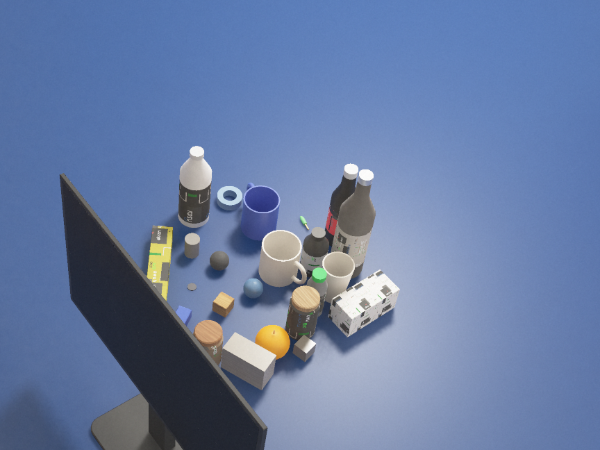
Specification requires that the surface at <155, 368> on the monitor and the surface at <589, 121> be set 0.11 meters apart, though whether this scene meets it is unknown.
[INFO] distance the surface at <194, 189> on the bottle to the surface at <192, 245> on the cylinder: 0.12 meters
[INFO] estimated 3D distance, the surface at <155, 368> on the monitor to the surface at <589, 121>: 1.47 meters
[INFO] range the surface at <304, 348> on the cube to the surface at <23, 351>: 0.57 meters
